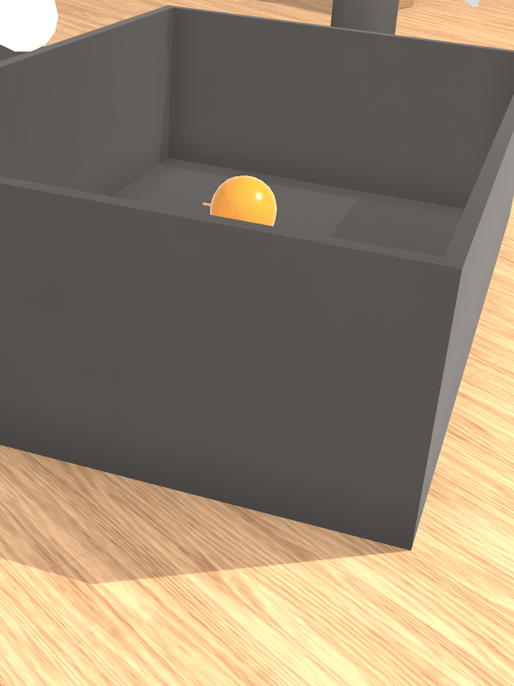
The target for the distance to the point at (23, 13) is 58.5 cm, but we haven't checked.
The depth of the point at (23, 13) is 102.3 cm.
